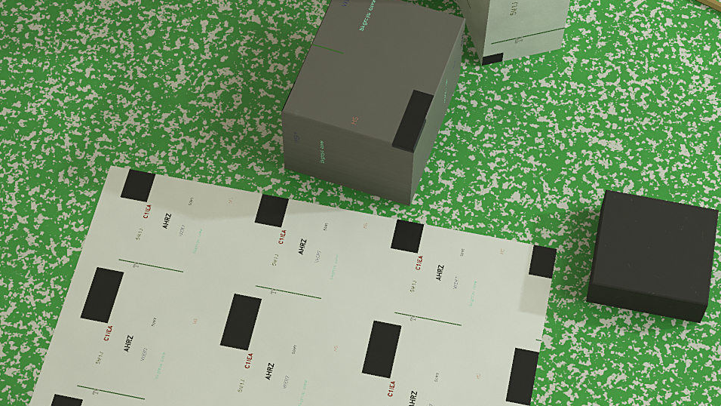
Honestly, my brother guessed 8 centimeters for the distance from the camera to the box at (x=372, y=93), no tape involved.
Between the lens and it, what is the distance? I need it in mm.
1015 millimeters
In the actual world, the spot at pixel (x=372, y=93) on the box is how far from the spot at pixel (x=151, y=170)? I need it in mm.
161 millimeters
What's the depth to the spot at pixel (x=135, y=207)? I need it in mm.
1050 millimeters
